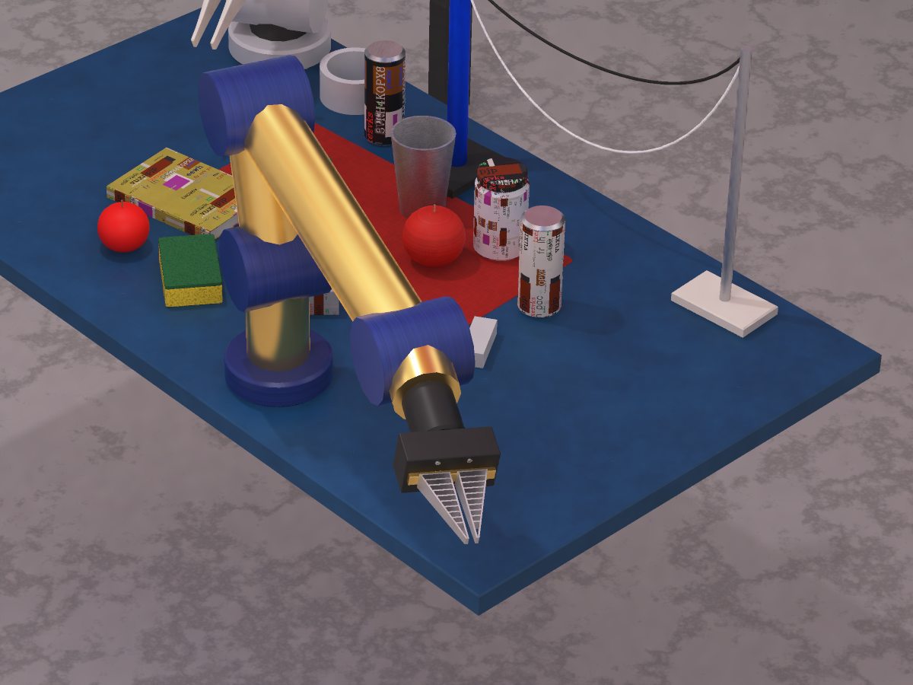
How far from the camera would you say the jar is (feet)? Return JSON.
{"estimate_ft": 12.2}

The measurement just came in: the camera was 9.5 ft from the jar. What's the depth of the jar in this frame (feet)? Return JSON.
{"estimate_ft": 9.5}

